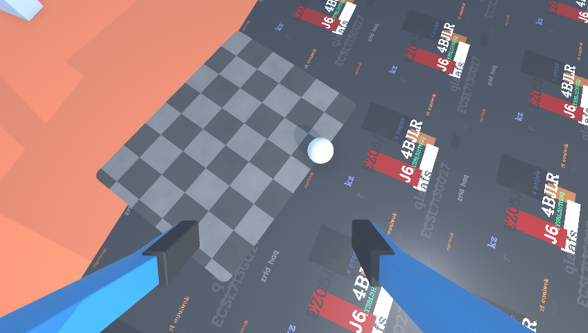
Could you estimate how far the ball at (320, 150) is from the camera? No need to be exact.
It's about 41 cm away.
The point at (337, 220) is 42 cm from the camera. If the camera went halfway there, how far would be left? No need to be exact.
That comes to 21 cm.
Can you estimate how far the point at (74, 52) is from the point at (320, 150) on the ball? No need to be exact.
Straight line: 175 cm.
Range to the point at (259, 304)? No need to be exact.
The camera is 38 cm from the point at (259, 304).
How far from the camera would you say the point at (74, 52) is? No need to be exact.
146 cm from the camera.
